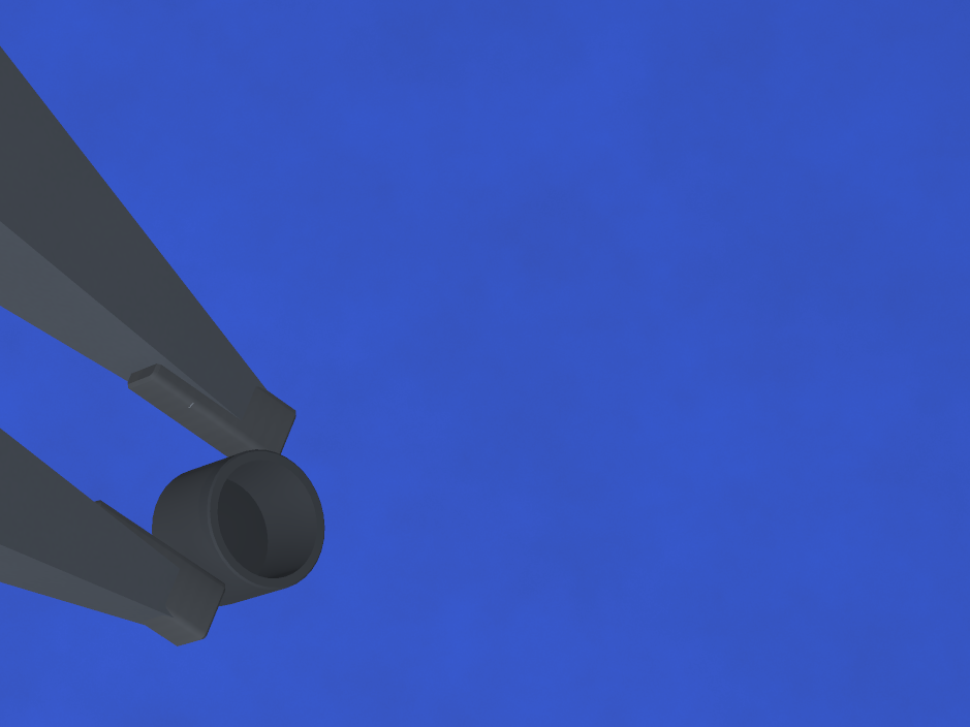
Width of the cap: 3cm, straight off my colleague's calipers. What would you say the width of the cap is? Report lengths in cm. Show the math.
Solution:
Physical size ≈ 3.0 cm (as stated)
So the width is 3.0 cm.
